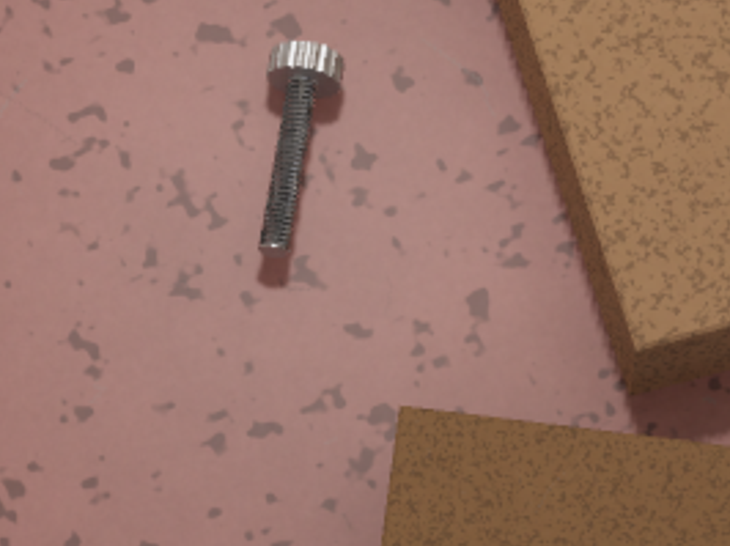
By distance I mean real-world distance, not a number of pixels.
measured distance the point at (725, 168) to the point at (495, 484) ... 3 inches
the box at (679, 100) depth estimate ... 42 inches
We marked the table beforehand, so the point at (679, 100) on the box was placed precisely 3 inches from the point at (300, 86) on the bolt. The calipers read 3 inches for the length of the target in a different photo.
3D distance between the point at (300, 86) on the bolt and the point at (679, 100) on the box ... 3 inches
